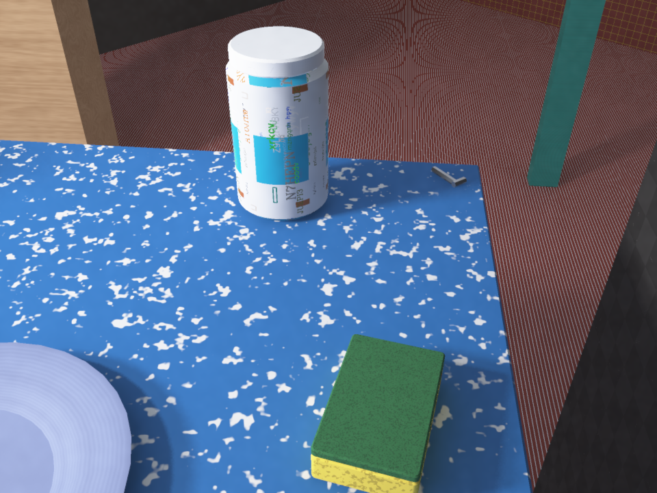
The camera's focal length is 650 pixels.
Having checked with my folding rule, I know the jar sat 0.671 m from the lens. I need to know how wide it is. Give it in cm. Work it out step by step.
Distance from the camera = 67.1 cm (your figure)
Edges: (231, 123), (328, 123)
Apparent size = 328 - 231 = 97 px
Physical size = distance from the camera * apparent size / focal length = 67.1 * 97 / 650 = 10.0 cm
